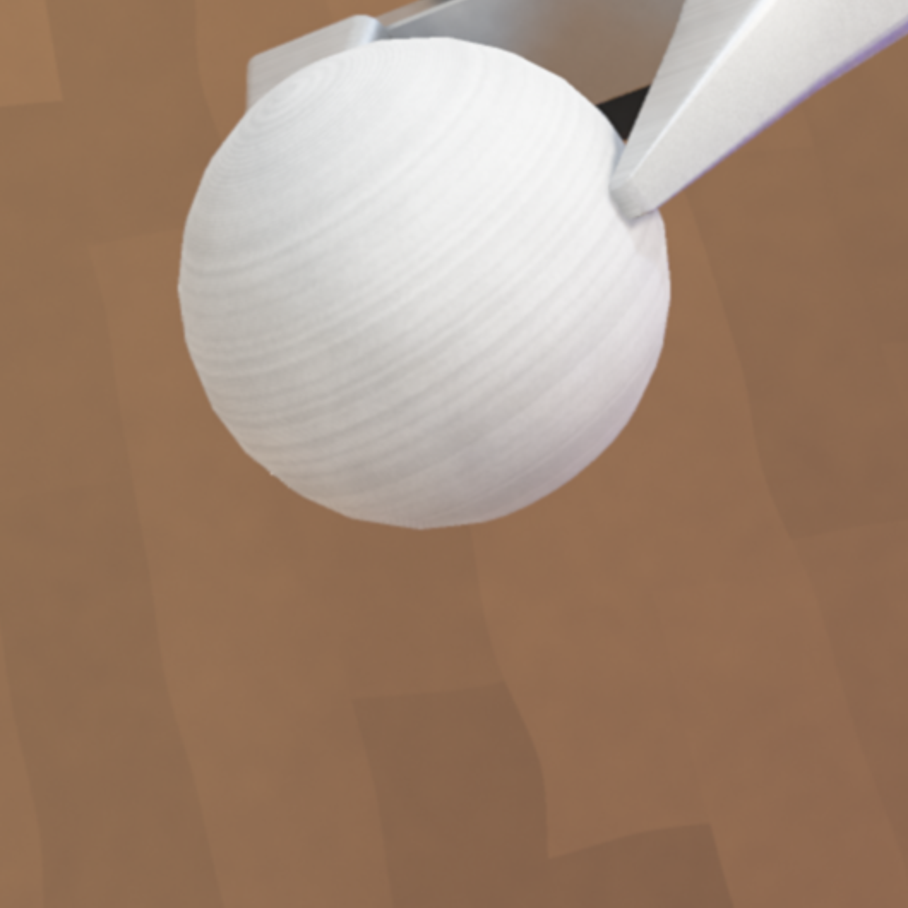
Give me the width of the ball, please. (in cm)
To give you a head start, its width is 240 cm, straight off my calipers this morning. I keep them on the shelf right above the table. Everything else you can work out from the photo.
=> Roughly 6.1 cm. The 240 cm figure must have the wrong number or unit.
